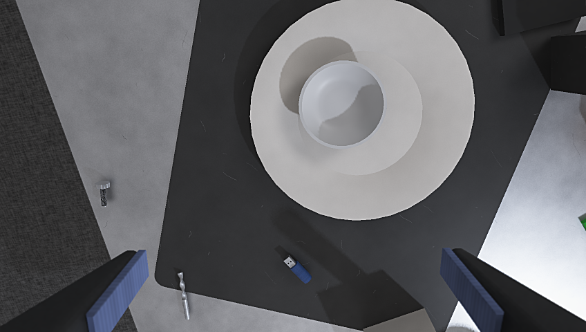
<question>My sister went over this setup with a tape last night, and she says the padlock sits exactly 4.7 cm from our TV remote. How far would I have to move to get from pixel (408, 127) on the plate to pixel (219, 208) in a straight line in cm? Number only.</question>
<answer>21.9</answer>
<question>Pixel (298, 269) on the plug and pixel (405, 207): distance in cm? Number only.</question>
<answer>13.6</answer>
